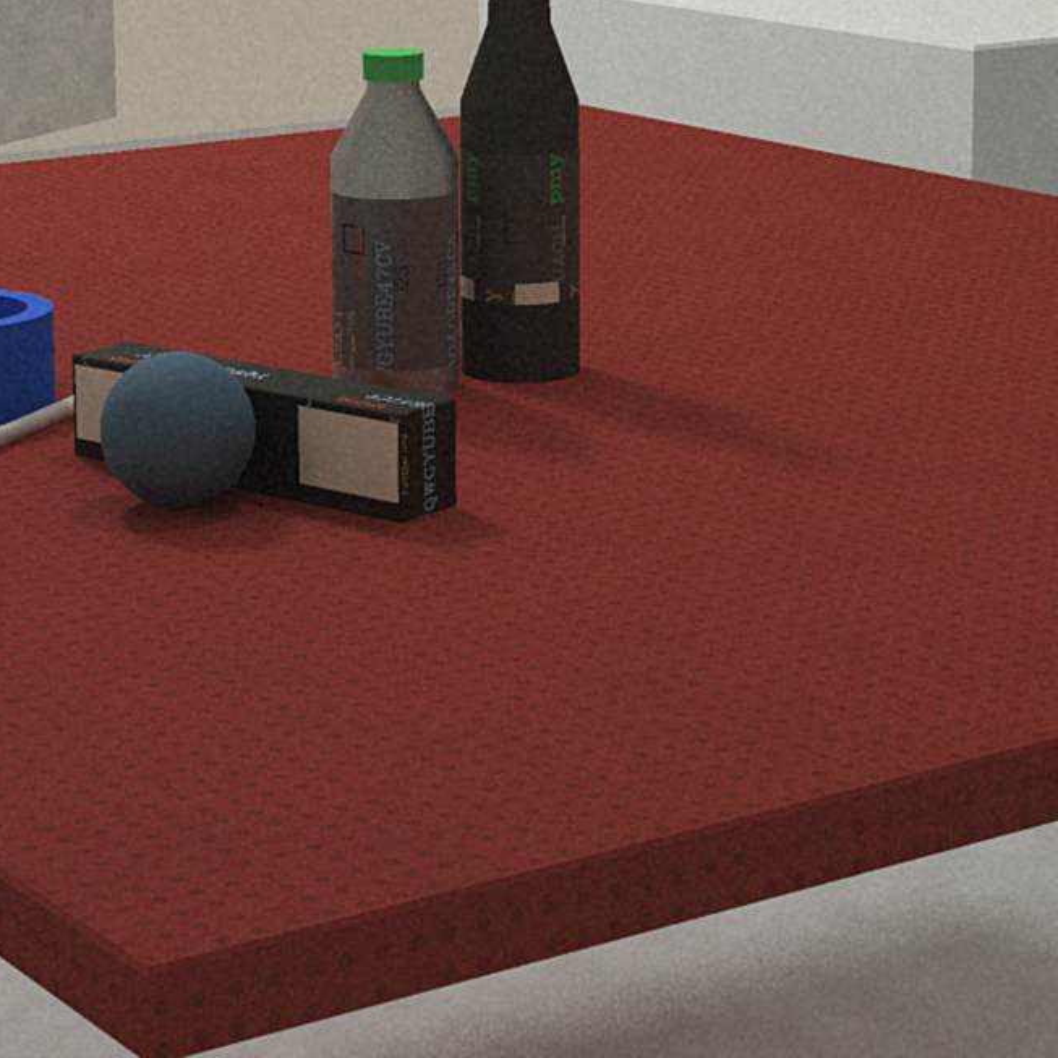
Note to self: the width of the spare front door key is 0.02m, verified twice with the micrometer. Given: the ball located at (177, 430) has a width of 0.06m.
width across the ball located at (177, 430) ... 0.06m
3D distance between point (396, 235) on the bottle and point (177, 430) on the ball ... 0.23m
